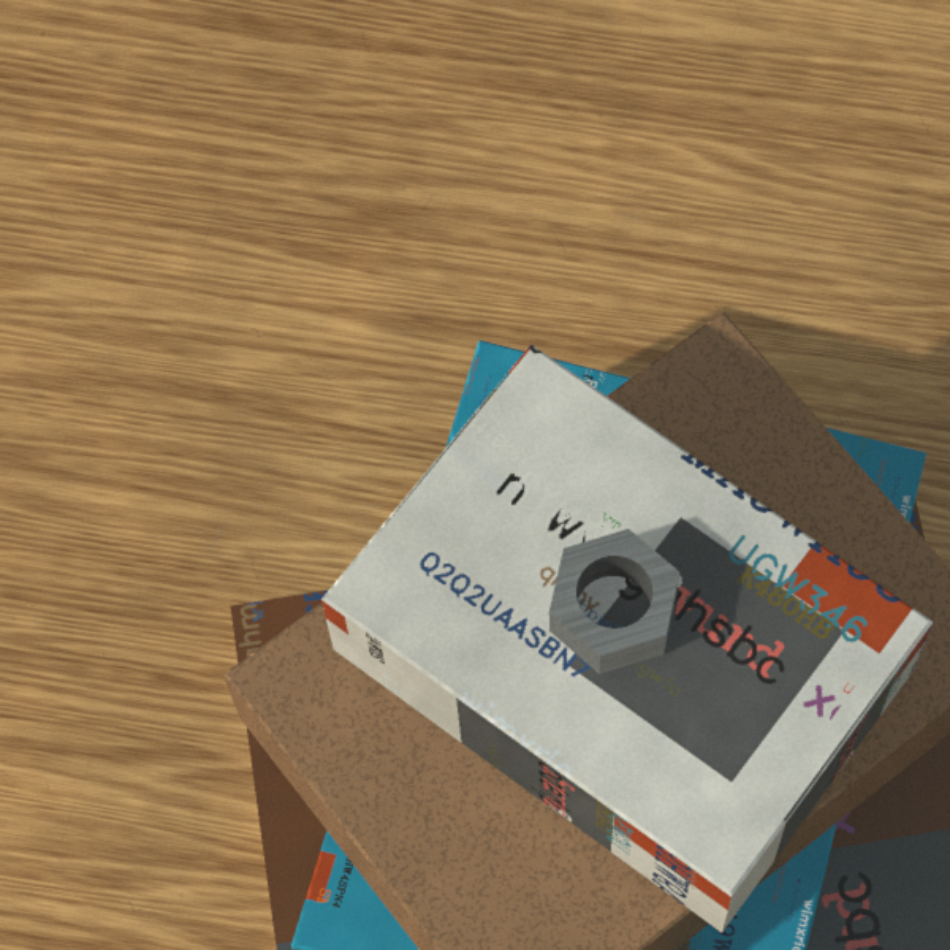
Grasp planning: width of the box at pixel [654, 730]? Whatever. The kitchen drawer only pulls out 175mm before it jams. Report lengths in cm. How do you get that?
Distance from the camera: about 62.1 cm
Endpoints: (420, 480), (832, 780)
Span in the image = sqrt((832 - 420)^2 + (780 - 480)^2) = 510 px
Focal length: about 2800 px
Actual span = distance from the camera * span in the image / focal length = 62.1 * 510 / 2800 = 11.3 cm
